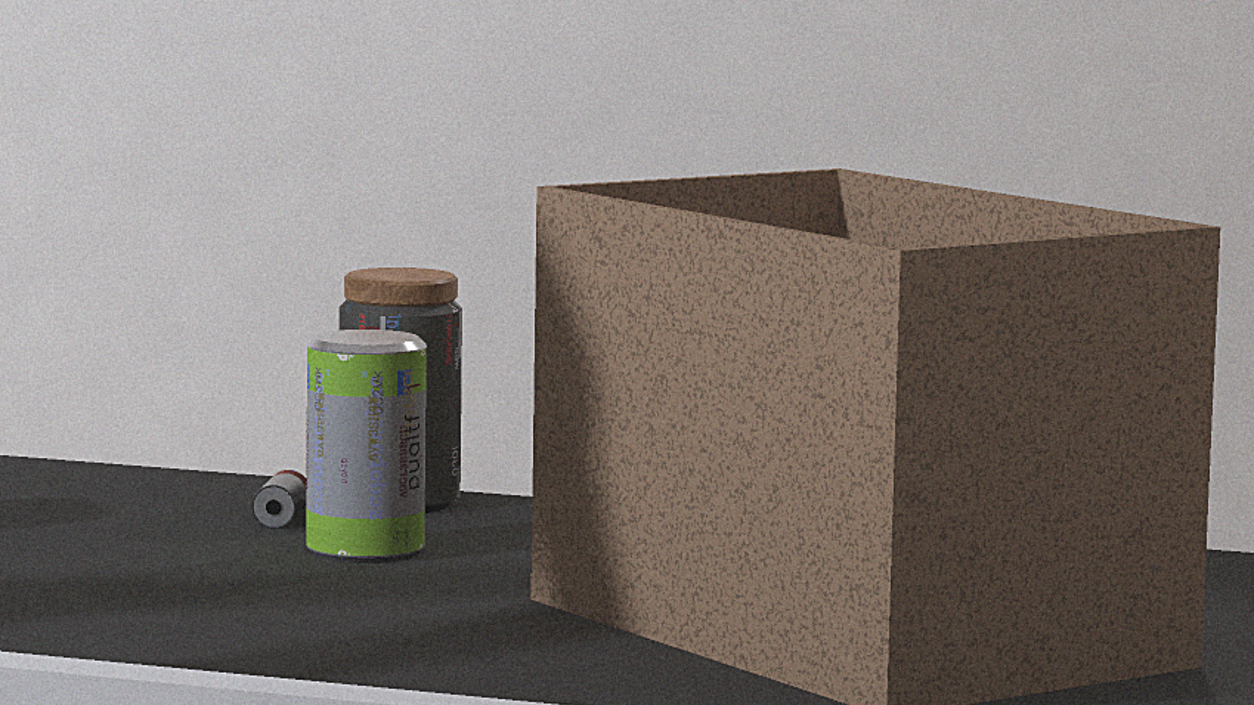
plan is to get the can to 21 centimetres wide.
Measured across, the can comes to 6 centimetres.
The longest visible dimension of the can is 13 centimetres.
